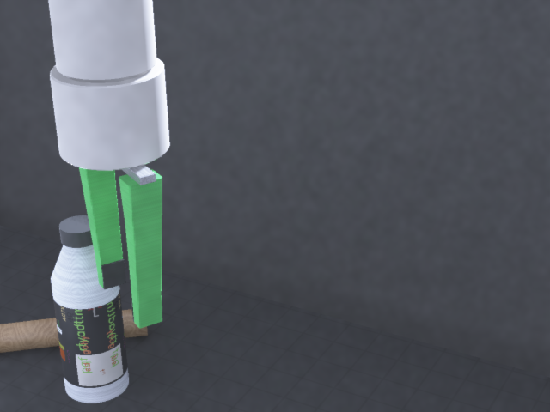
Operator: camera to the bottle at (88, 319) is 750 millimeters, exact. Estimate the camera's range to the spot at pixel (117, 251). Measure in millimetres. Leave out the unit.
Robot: 699
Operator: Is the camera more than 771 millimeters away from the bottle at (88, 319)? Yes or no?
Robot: No
